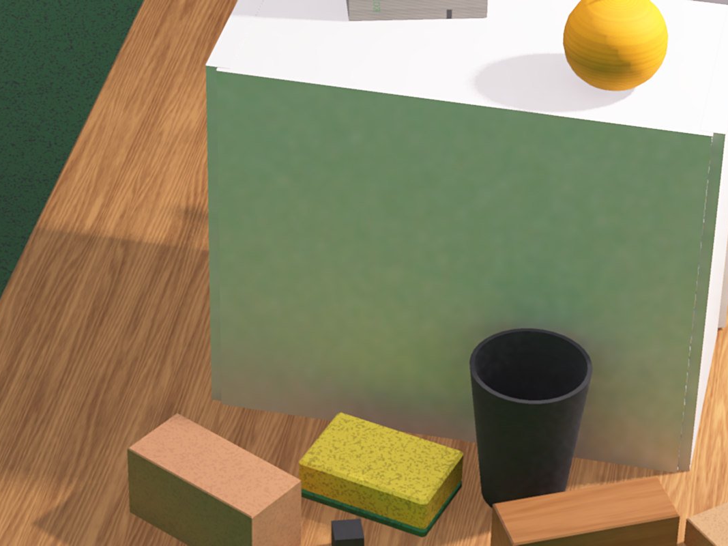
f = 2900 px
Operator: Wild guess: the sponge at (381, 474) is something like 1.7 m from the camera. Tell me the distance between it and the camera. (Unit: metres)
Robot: Roughly 1.83 m.
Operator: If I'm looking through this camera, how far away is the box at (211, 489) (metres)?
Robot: Roughly 1.78 m.
